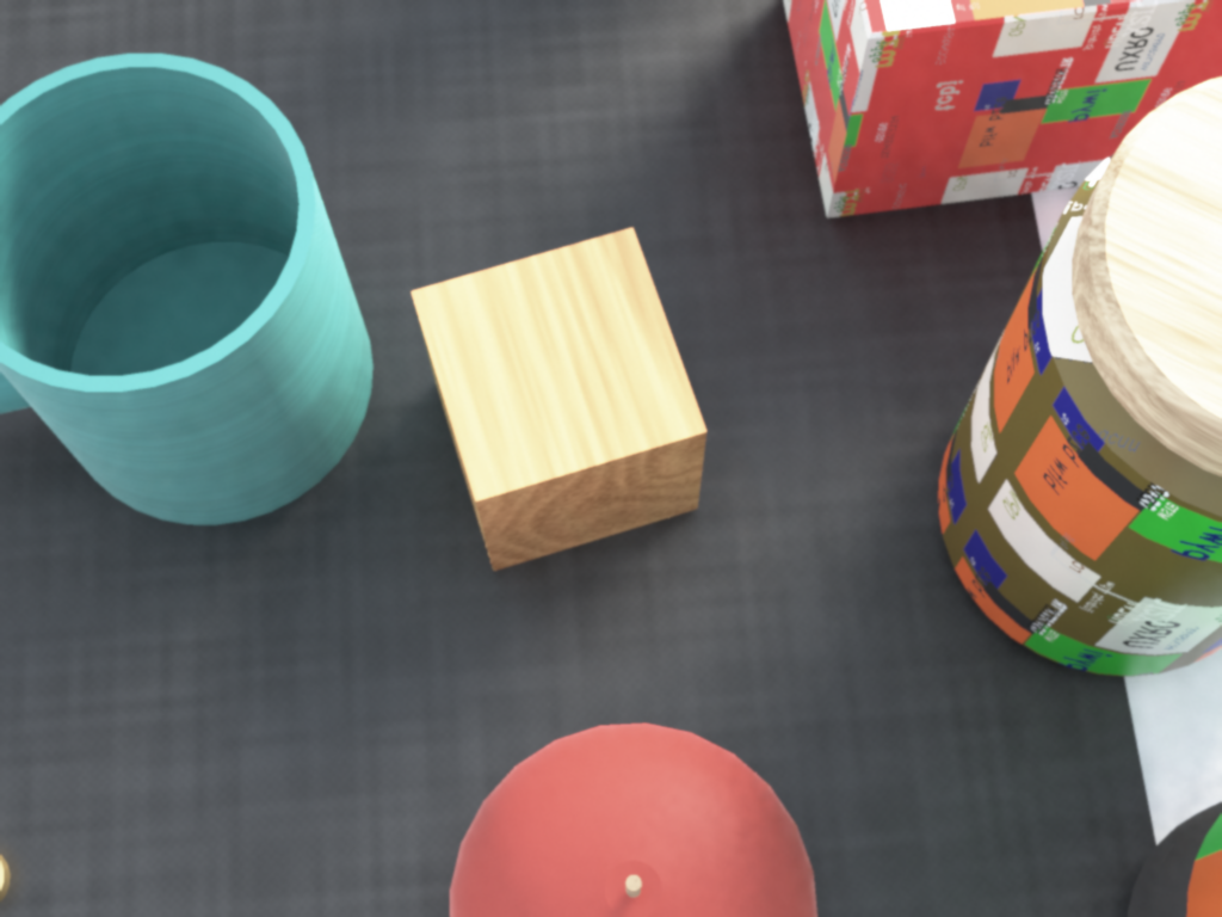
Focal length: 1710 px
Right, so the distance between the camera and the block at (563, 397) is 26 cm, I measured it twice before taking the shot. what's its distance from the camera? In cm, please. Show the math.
Distance = 26.0 cm, as given
Answer: 26.0 cm
